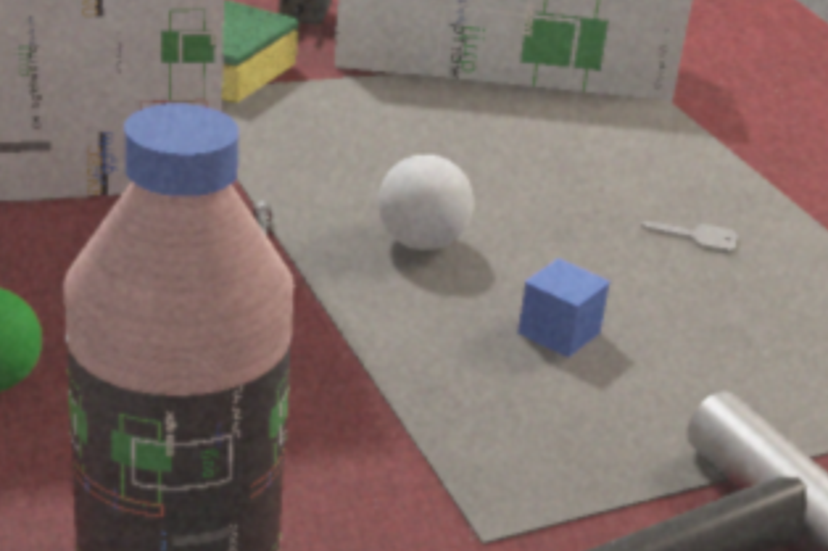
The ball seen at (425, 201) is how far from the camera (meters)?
About 0.65 m.
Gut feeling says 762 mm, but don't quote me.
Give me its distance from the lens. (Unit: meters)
About 0.65 m.
